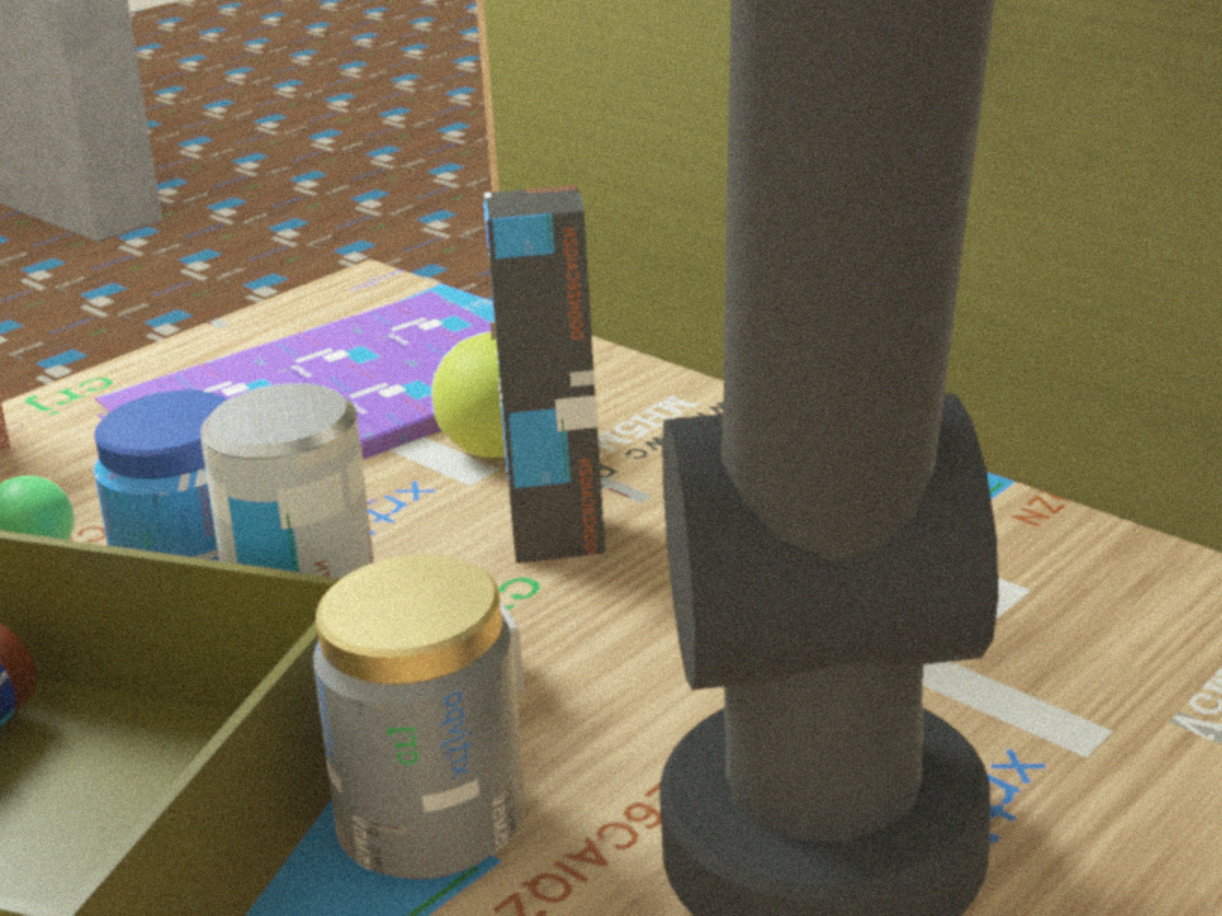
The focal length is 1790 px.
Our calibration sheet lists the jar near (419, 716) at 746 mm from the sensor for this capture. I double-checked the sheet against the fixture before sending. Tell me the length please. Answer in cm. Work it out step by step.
Depth ≈ 74.6 cm (from the question)
Opposite edges: (400, 558), (442, 876)
Size in pixels = √((442 − 400)² + (876 − 558)²) = 321 px
Real size = depth × size in pixels ÷ focal length = 74.6 × 321 ÷ 1790 = 13.4 cm
